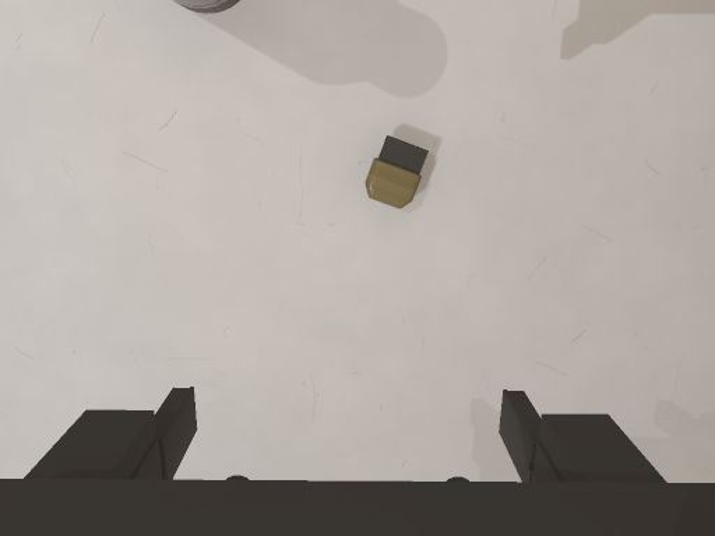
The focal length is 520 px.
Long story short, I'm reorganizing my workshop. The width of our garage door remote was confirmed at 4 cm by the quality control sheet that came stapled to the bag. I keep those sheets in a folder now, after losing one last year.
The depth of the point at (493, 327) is 31.7 cm.
